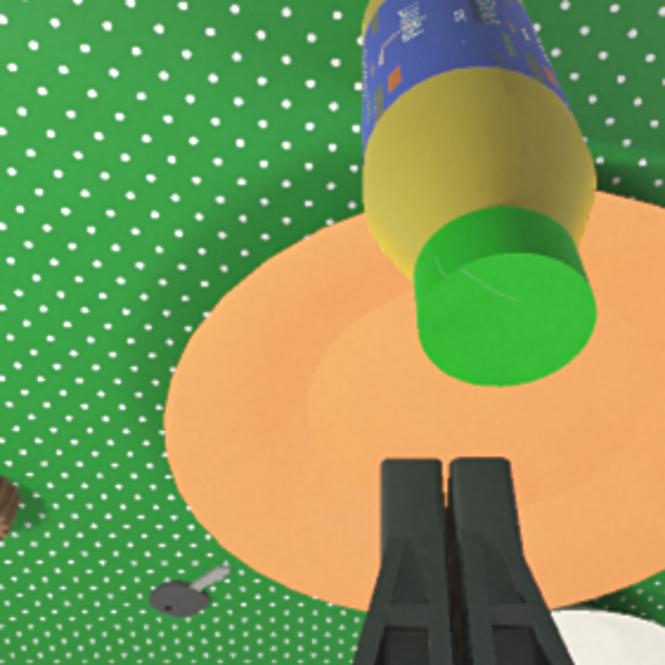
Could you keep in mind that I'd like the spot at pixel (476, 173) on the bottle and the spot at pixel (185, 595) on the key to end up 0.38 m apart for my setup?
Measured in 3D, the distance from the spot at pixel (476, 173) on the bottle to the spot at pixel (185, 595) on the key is 0.33 m.
